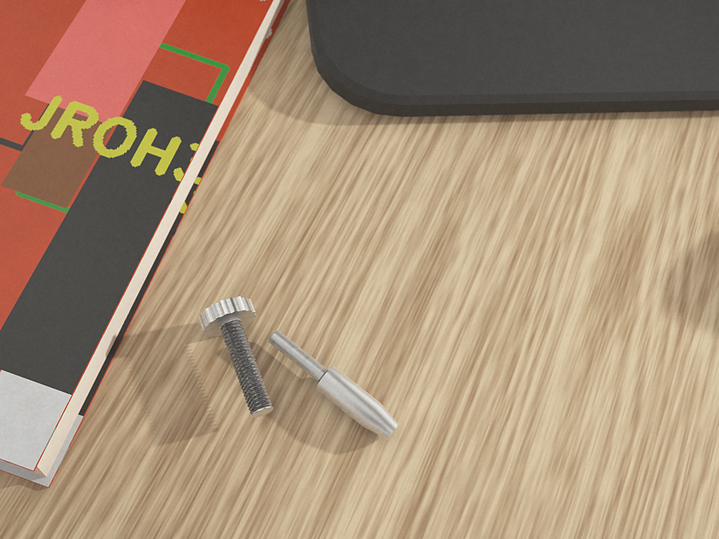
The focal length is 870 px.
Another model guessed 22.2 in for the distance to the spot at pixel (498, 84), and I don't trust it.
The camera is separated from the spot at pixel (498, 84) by 10.5 in.
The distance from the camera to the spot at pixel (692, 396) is 9.4 in.
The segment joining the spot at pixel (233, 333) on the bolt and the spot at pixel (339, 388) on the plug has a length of 1.2 in.
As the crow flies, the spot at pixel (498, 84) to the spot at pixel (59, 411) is 6.2 in.
